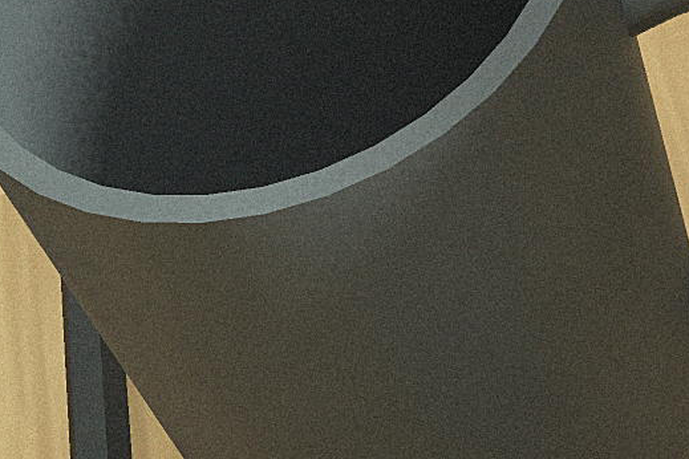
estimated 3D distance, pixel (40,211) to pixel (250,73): 7 cm
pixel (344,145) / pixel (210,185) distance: 2 cm
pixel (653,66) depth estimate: 33 cm
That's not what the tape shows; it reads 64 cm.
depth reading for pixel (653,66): 64 cm
